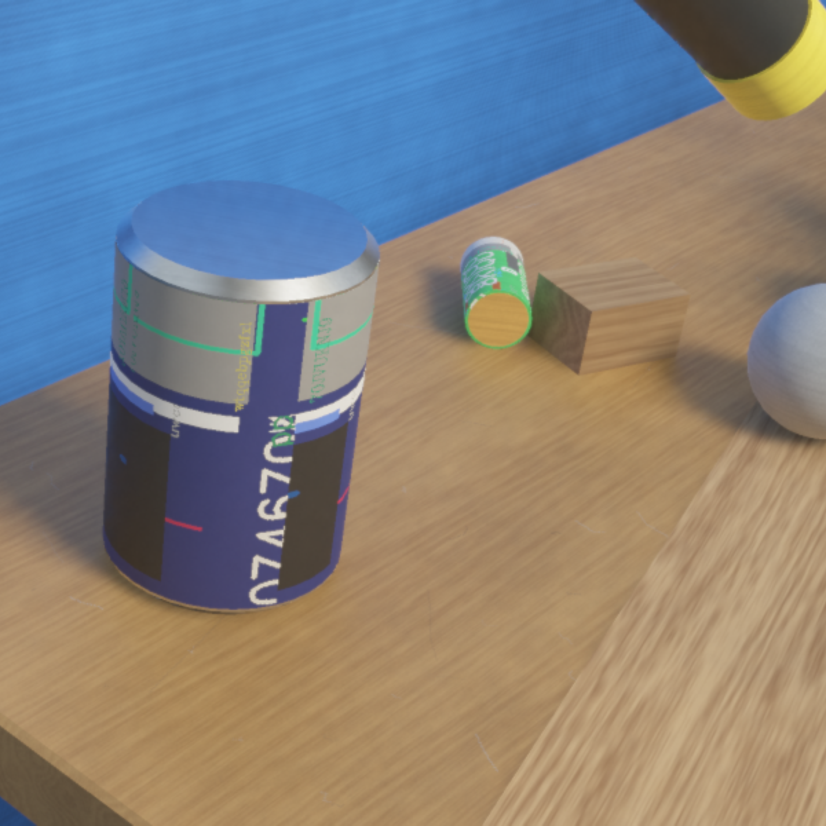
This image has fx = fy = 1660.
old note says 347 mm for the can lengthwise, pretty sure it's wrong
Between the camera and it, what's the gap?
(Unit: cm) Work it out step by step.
Real size ≈ 12.6 cm
Opposite edges: (231, 612), (250, 182)
Size in the image = √((250 - 231)² + (612 - 182)²) = 430 px
Distance = focal length · real size / size in the image = 1660 · 12.6 / 430 = 48.6 cm
